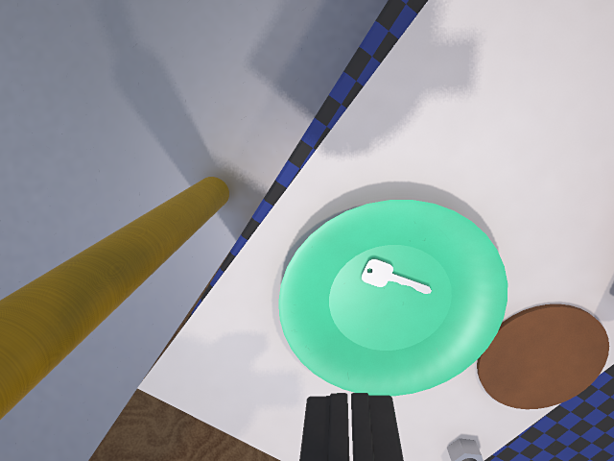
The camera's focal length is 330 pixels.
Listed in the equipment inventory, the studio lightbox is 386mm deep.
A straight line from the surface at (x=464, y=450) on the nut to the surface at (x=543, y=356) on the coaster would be 105mm long.
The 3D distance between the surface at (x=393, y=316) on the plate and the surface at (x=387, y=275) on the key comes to 36mm.
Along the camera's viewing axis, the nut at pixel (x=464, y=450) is 270mm out.
